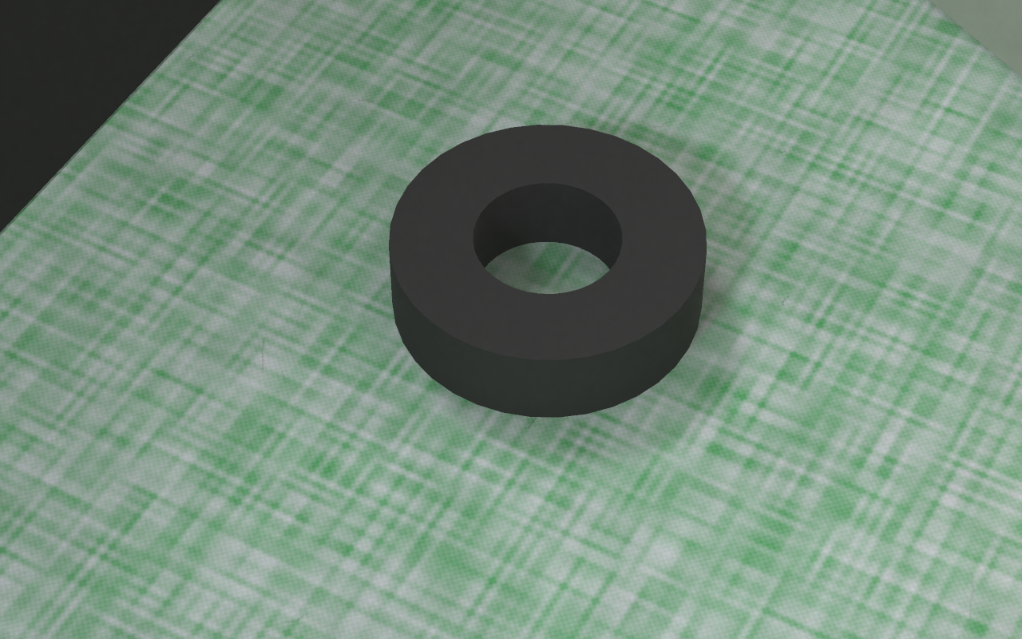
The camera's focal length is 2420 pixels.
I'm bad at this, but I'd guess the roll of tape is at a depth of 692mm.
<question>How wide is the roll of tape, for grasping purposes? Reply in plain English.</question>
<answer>The width of the roll of tape is 66mm.</answer>
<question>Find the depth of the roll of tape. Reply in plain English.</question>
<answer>The roll of tape has a depth from the camera of 499mm.</answer>
